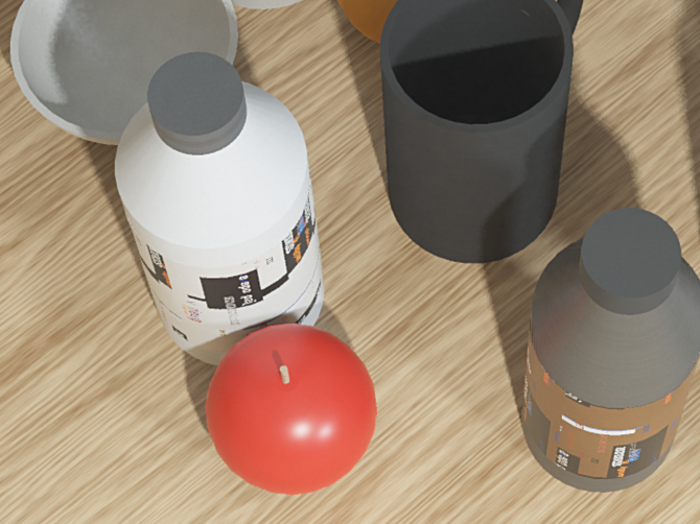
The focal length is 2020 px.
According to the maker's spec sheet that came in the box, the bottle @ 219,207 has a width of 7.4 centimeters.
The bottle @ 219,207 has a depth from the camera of 77.2 centimeters.
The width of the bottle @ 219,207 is 7.4 centimeters.
